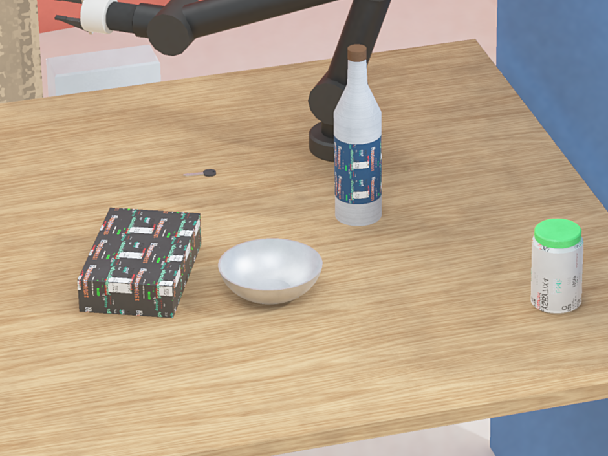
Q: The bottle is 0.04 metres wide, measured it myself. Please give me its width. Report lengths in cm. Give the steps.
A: True span ≈ 4.0 cm (given)
So the width is 4.0 cm.
